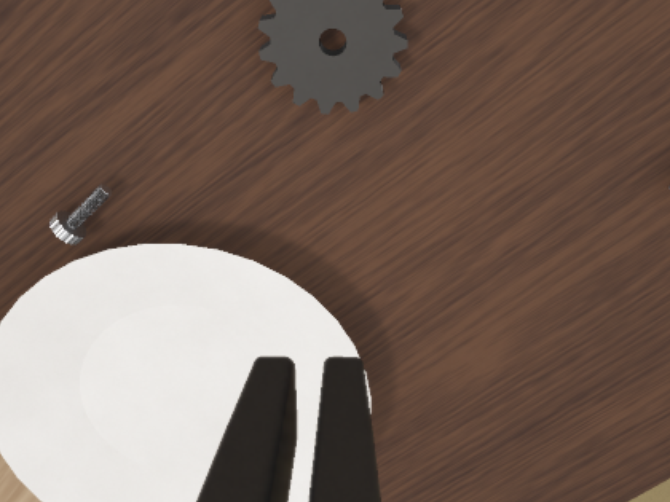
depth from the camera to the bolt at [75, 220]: 13.8 inches
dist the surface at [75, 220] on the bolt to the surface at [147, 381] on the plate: 3.4 inches
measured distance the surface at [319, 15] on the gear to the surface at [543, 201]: 4.8 inches
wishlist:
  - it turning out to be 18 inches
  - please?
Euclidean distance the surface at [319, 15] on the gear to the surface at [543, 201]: 4.8 inches
